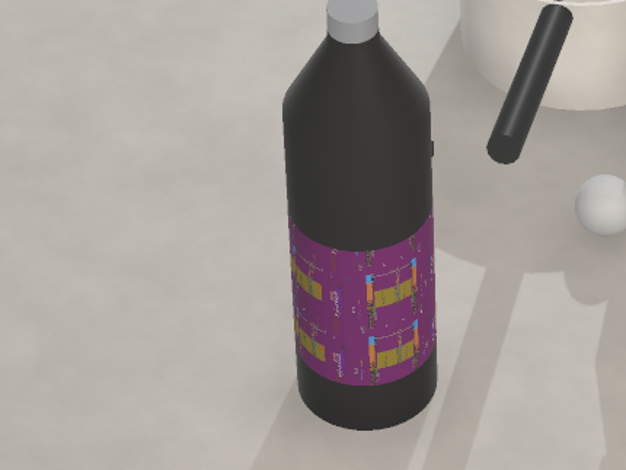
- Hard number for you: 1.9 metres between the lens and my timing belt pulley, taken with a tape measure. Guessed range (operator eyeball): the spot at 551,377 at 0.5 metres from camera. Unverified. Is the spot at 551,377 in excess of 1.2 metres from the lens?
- yes
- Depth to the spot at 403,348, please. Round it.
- 2.7 metres
